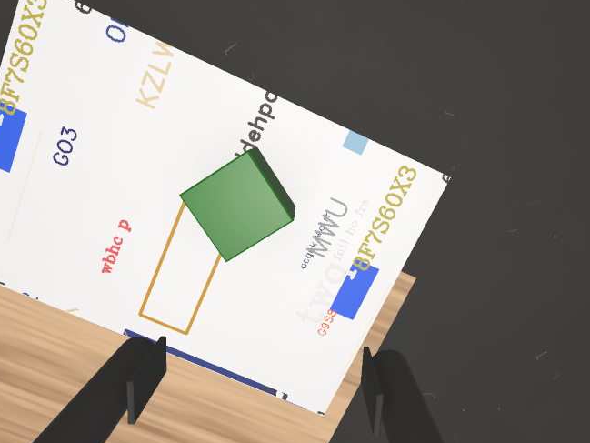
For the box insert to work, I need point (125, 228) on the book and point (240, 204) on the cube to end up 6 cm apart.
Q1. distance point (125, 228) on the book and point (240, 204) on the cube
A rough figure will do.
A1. roughly 7 cm

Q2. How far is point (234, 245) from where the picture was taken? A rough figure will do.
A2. roughly 16 cm

